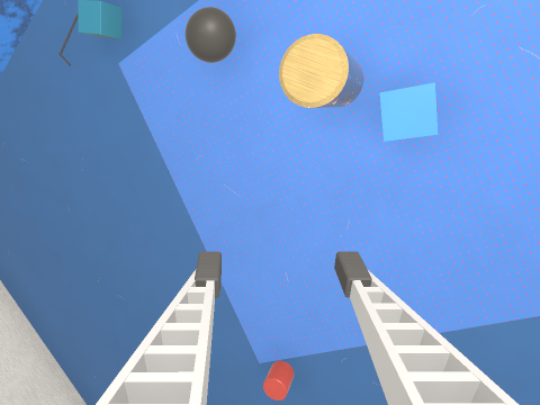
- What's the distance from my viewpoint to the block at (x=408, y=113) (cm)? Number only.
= 34.1
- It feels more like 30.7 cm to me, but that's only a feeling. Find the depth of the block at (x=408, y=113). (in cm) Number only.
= 34.1
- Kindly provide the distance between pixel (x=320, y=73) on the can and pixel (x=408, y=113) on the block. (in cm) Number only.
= 11.4
